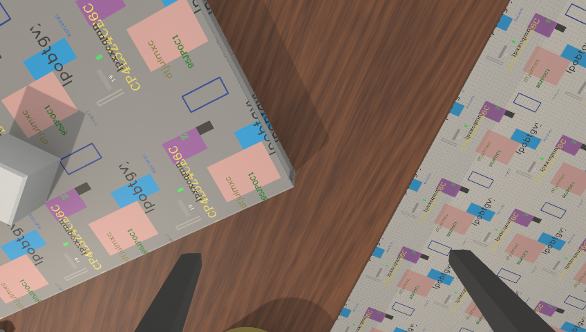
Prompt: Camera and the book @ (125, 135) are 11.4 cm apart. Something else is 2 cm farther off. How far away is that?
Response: It works out to 13.4 cm.

